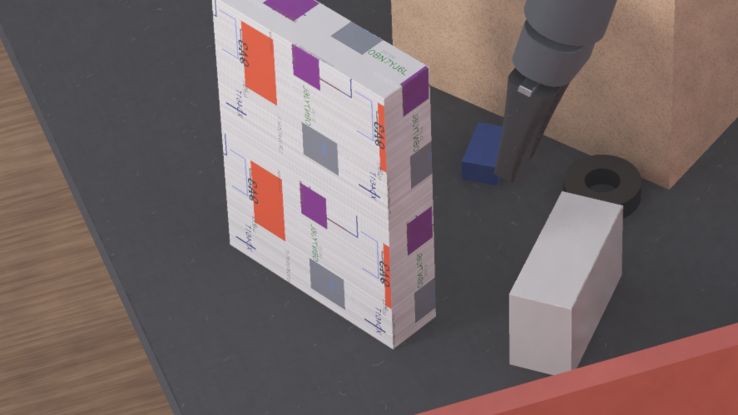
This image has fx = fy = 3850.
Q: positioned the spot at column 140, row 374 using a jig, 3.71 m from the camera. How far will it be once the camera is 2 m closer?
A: 1.71 m
